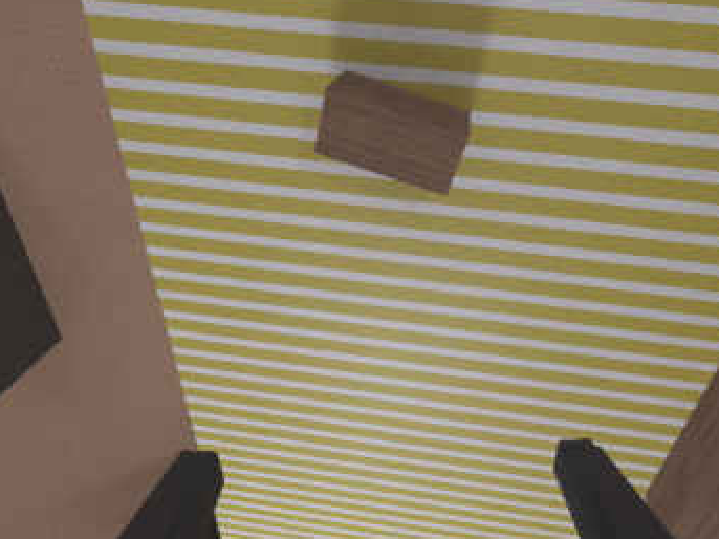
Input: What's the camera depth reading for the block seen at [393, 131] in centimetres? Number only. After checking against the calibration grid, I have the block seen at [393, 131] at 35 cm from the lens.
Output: 35
